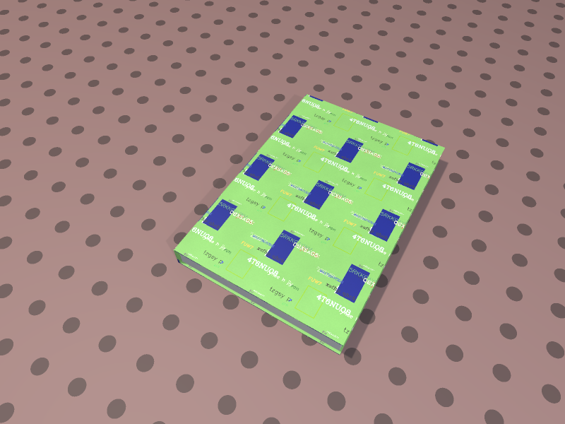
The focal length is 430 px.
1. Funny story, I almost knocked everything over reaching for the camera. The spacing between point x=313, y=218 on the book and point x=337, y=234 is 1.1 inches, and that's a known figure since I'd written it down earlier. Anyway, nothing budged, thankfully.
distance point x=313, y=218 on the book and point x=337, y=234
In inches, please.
1.1
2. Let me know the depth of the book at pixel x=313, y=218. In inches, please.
16.6
